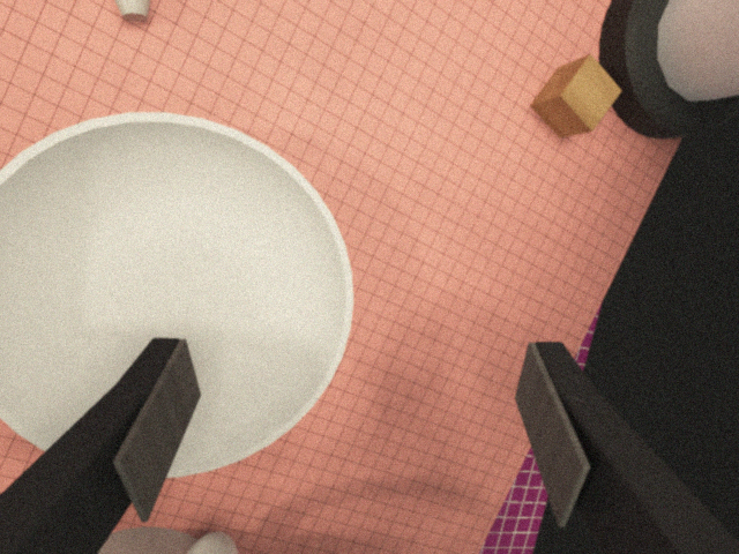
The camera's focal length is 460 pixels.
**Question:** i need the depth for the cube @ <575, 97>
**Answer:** 20.7 cm

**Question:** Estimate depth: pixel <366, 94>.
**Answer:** 20.5 cm

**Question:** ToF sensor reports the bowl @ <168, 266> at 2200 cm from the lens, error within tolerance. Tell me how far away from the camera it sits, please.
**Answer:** About 19 cm, going by the photo. Is 2200 cm a typo?

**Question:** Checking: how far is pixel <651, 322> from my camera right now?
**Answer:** 113.9 cm

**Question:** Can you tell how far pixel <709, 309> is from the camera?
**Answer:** 118.6 cm

